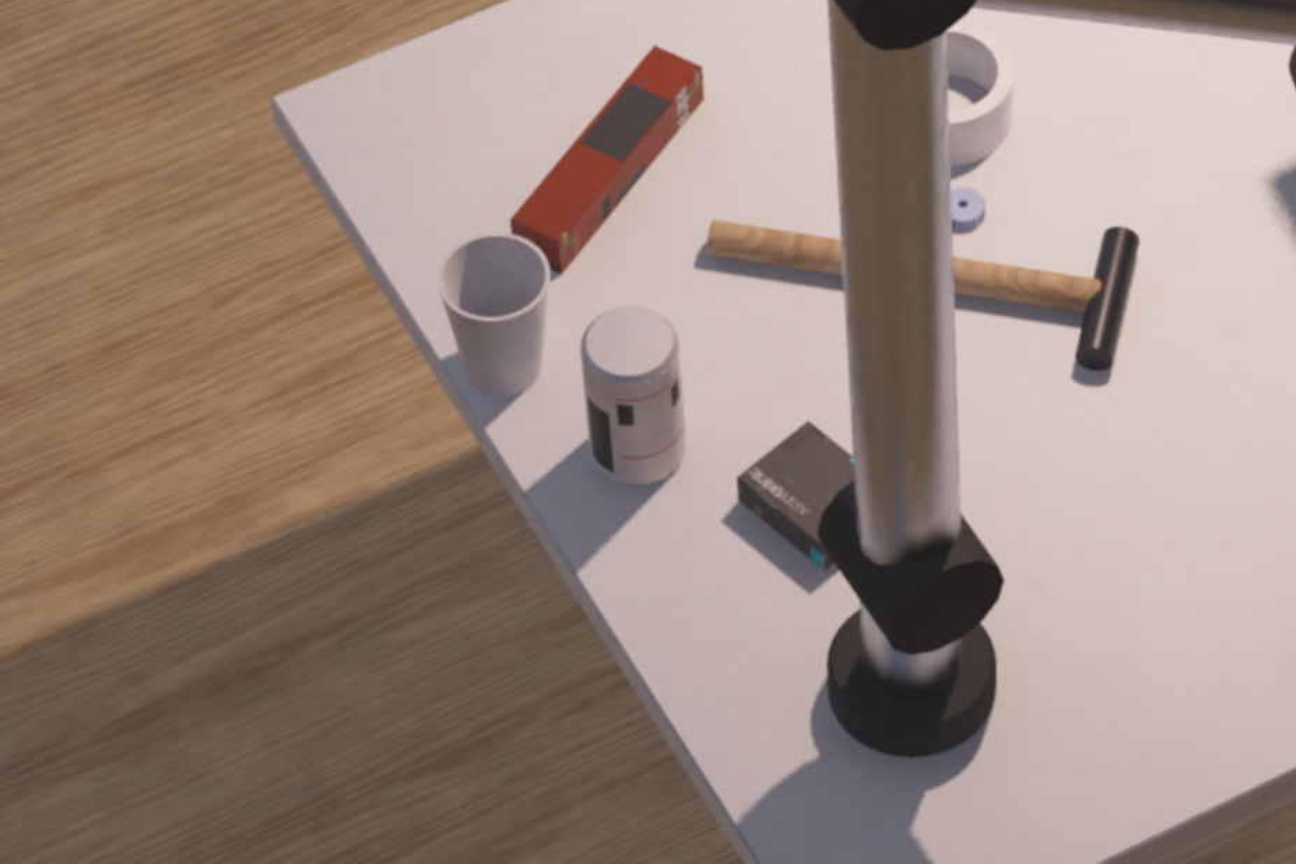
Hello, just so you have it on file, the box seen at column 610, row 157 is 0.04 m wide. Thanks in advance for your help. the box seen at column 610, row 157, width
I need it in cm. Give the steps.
Physical size ≈ 4.0 cm (as stated)
So the width is 4.0 cm.
